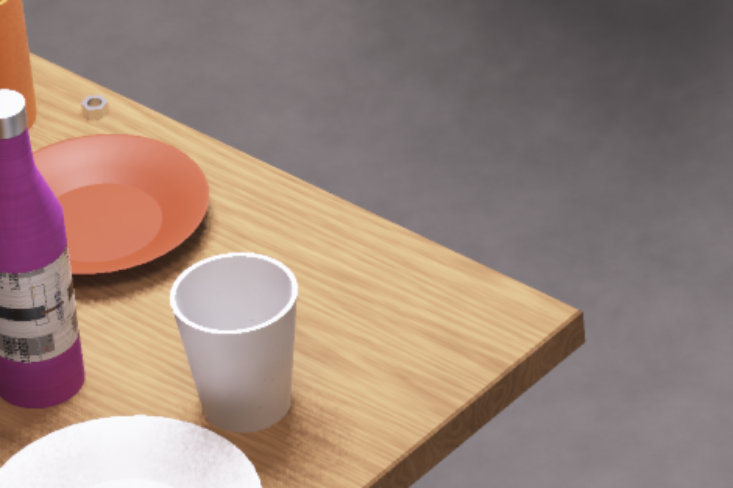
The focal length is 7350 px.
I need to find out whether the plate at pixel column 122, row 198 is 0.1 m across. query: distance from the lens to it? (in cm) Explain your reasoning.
Real span ≈ 9.7 cm
Opposite edges: (64, 215), (198, 168)
Span in the image = √((198 - 64)² + (215 - 168)²) = 142 px
Depth = focal length · real span / span in the image = 7350 · 9.7 / 142 = 502.1 cm
